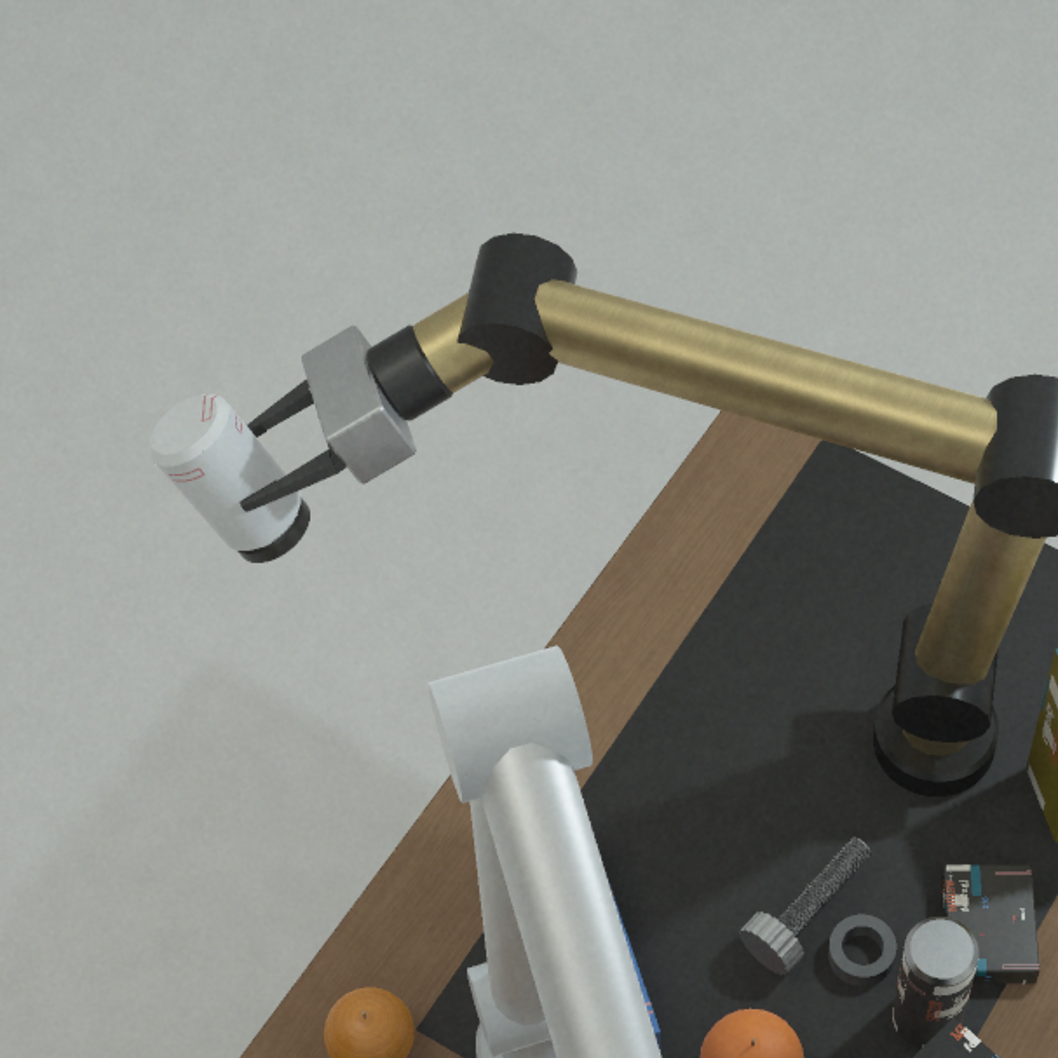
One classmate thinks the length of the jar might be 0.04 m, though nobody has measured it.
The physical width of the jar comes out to 0.06 m.
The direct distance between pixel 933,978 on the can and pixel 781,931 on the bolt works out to 0.15 m.
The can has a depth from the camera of 1.86 m.
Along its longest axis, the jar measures 0.13 m.
